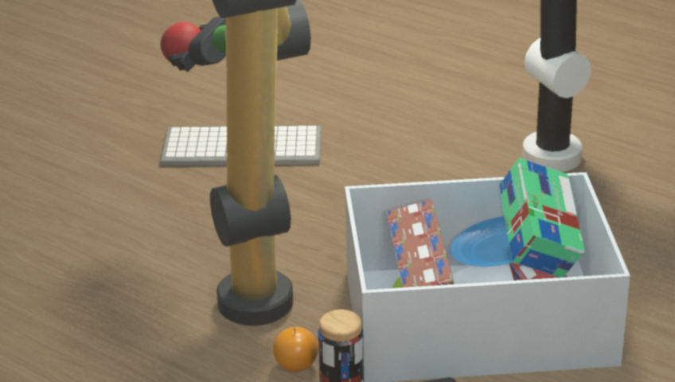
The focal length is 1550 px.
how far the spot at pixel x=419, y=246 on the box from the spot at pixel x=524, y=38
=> 1.07 metres
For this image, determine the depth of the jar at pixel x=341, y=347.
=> 2.29 metres
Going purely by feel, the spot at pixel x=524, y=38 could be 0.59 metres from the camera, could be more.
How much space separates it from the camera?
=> 3.38 metres
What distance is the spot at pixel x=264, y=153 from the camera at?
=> 2.35 metres
